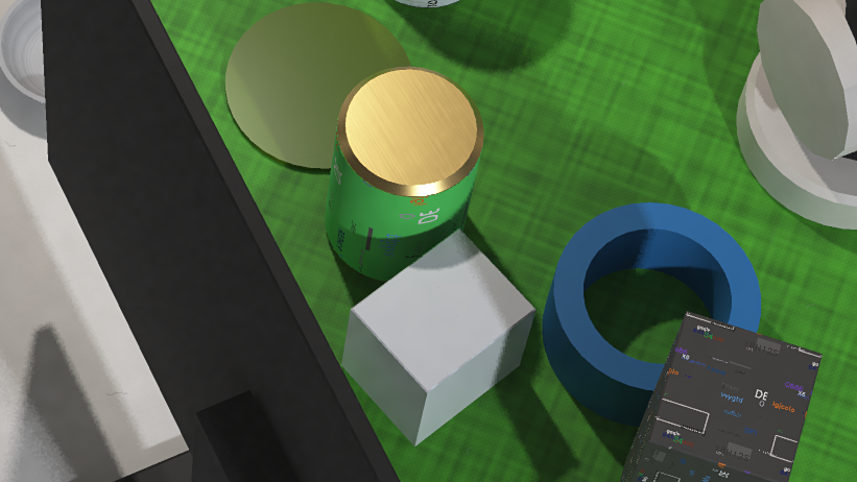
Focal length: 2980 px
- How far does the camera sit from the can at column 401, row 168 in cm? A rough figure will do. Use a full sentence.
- In camera coordinates, the can at column 401, row 168 has a depth of 148 centimetres.
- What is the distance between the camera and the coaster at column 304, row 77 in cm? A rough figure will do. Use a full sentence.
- The camera sees the coaster at column 304, row 77 at a depth of 163 centimetres.
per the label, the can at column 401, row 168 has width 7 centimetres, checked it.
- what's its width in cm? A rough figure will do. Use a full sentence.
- The width across the can at column 401, row 168 works out to 7 centimetres.
